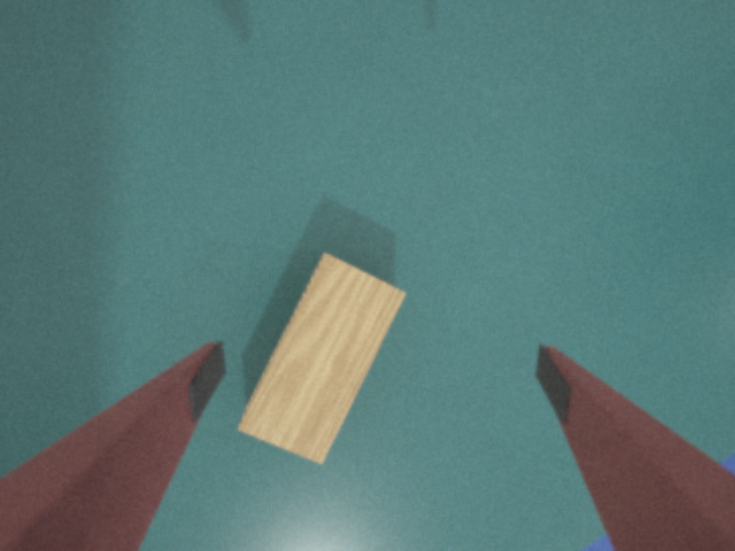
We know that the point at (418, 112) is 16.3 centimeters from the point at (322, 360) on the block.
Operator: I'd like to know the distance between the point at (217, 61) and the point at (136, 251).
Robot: Approximately 11.9 centimeters.
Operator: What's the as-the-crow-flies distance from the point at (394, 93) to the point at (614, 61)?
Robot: Approximately 15.4 centimeters.
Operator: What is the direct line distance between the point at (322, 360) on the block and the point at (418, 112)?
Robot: 16.3 centimeters.
